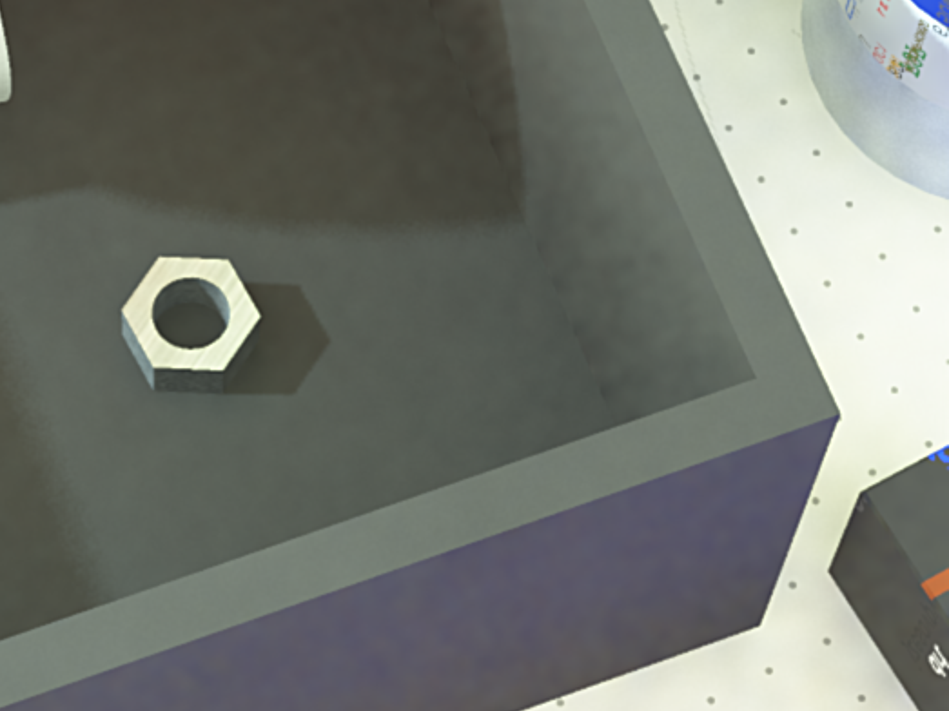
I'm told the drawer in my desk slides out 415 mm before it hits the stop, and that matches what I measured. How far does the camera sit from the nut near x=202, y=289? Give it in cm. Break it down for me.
Actual span ≈ 2.9 cm
Endpoints: (122, 325), (258, 325)
Span in the image = 258 − 122 = 136 px
Focal length ≈ 4370 px
Depth = focal length × actual span ÷ span in the image = 4370 × 2.9 ÷ 136 = 93.2 cm
